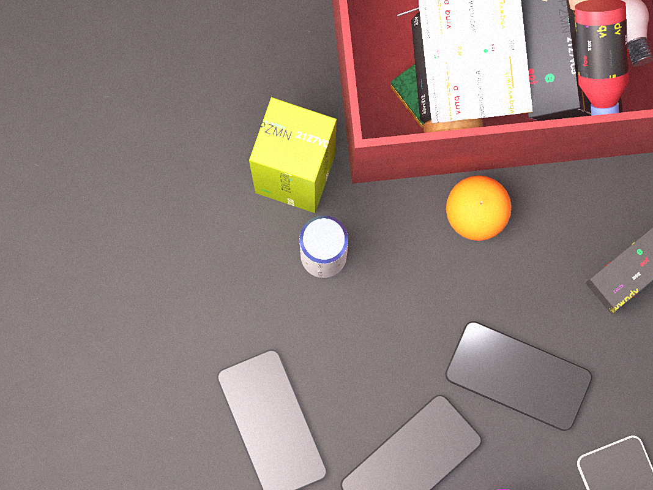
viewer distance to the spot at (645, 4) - 2.35 metres.
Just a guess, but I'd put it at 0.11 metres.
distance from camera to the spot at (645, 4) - 2.35 metres.
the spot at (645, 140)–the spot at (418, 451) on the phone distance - 0.43 metres.
